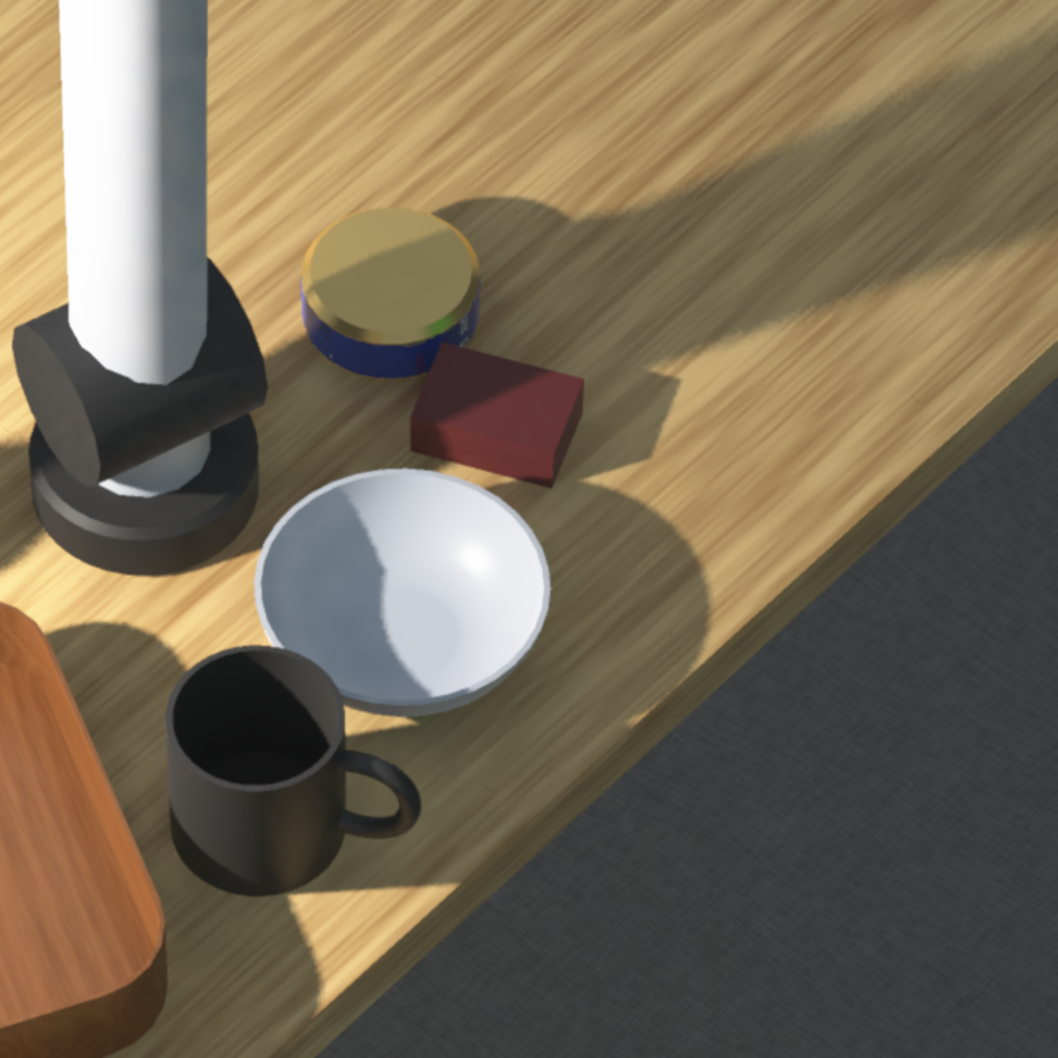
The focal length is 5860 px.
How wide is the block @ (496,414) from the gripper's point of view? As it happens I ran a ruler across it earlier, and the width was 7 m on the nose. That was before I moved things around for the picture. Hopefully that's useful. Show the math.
7 m can't be right, so I'll go by the picture.
Distance from the camera ≈ 273.8 cm
Edge pixels: (420, 394), (573, 435)
Size in pixels = √((573 - 420)² + (435 - 394)²) = 158 px
Physical size = distance from the camera × size in pixels / focal length = 273.8 × 158 / 5860 = 7.4 cm
